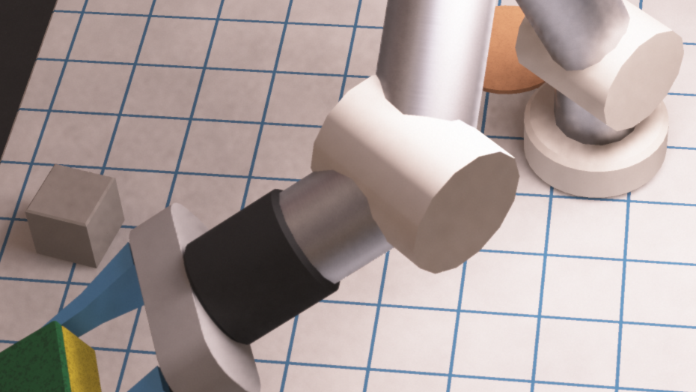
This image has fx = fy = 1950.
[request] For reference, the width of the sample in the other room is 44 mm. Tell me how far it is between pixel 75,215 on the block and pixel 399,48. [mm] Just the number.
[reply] 362
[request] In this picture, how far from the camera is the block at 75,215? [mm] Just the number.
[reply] 1337
